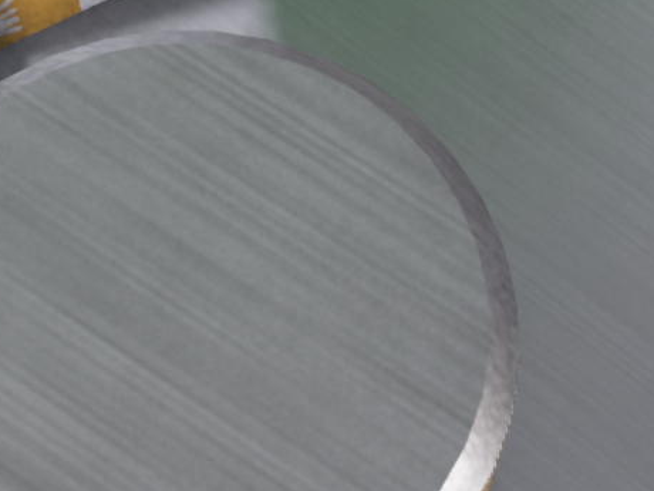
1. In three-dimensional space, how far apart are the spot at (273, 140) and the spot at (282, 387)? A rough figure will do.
~3 centimeters
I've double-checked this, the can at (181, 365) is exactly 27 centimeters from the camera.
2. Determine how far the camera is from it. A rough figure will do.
27 centimeters
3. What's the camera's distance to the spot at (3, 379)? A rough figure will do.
~27 centimeters
